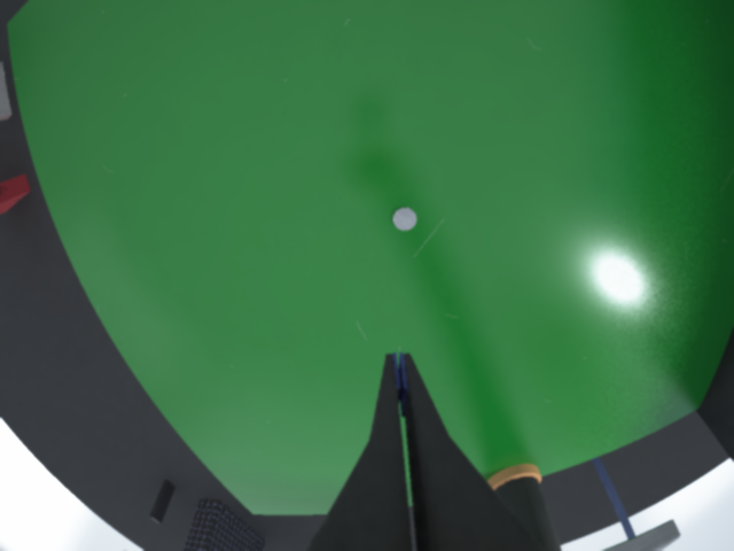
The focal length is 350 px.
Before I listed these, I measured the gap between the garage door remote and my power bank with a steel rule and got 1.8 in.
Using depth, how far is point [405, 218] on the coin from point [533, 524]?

About 17.1 in.

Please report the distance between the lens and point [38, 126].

I'd estimate 9.1 in.

